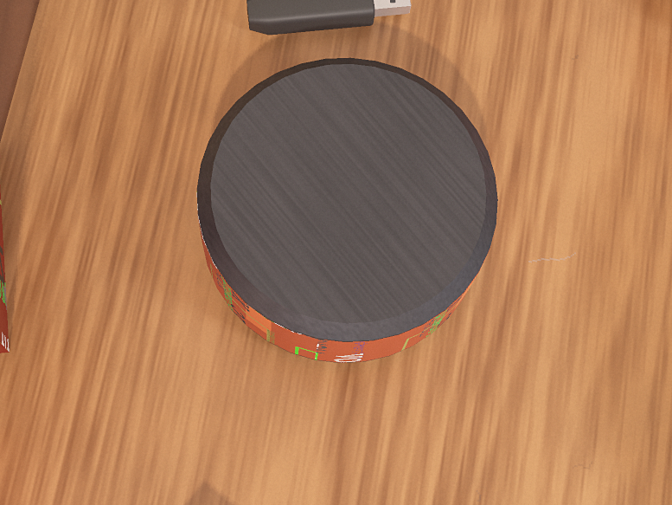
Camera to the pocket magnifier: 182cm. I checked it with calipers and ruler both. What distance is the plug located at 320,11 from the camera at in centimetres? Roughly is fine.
38cm
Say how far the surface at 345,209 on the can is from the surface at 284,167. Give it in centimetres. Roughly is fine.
2cm
